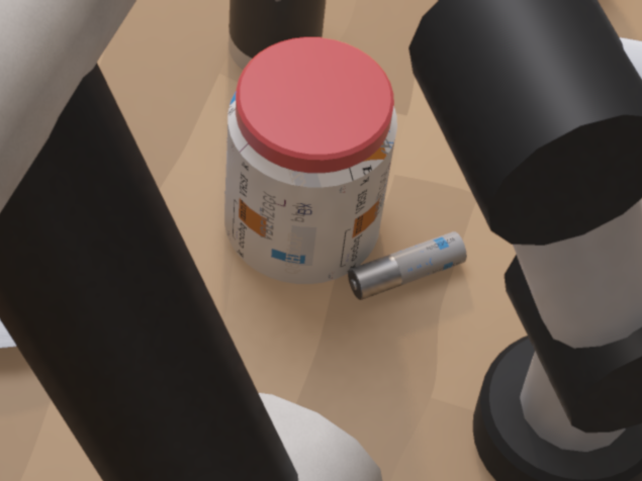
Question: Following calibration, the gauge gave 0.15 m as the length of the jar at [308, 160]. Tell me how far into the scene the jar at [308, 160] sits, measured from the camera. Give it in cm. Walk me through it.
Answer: True size ~ 15.0 cm (your figure)
Opposite edges: (286, 280), (326, 38)
Apparent size = sqrt((326 - 286)**2 + (280 - 38)**2) = 245 px
Focal length ~ 1700 px
Distance = focal length * true size / apparent size = 1700 * 15.0 / 245 = 104.1 cm
